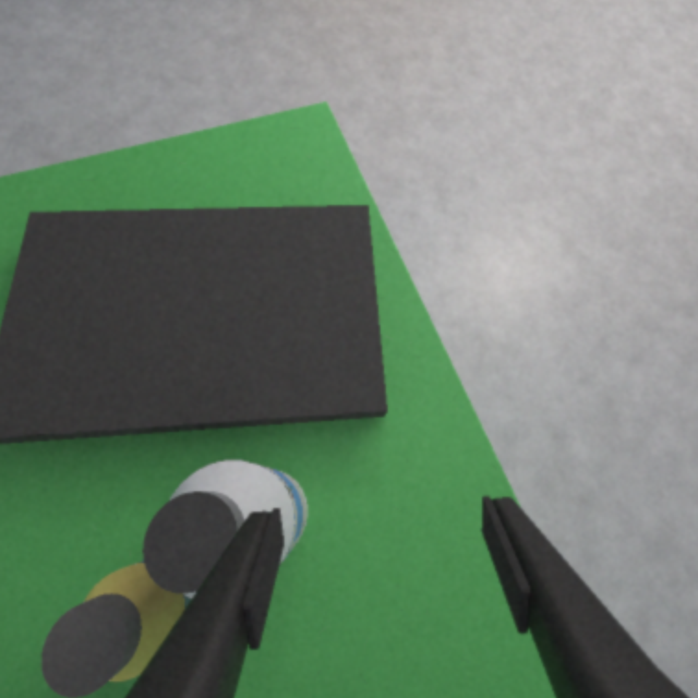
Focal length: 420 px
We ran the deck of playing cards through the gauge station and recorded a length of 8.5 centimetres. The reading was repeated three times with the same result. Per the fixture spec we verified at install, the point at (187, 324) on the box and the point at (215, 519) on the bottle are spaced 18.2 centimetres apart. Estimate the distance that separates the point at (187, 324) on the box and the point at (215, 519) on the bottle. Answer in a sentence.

The point at (187, 324) on the box and the point at (215, 519) on the bottle are 18.2 centimetres apart.

